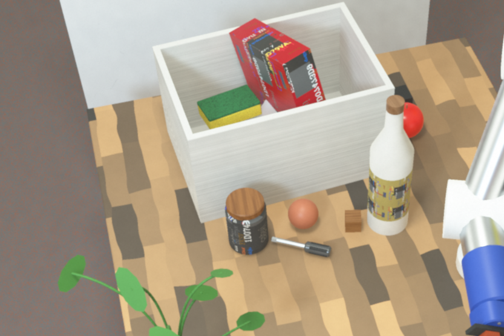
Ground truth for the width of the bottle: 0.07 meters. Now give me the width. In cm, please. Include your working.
Actual size: about 7.0 cm (given)
There's nothing to calculate: the width is 7.0 cm.
